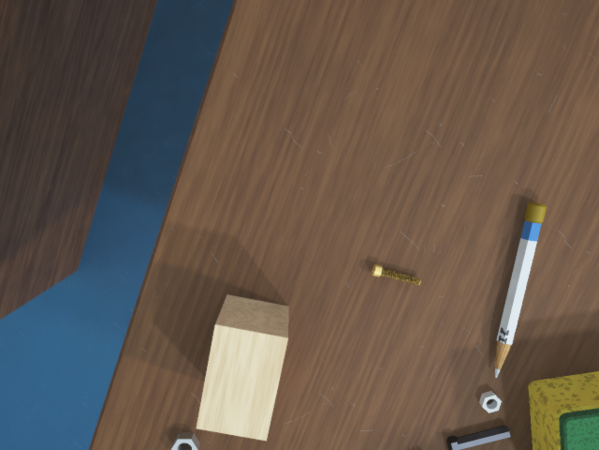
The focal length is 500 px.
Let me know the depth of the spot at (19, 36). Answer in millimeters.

502

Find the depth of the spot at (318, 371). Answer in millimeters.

277

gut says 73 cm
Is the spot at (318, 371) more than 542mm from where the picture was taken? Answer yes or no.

no

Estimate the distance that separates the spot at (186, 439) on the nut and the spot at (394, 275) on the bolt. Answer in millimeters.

147

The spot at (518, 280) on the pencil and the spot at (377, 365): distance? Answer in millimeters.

88

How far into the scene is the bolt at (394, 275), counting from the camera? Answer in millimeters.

263

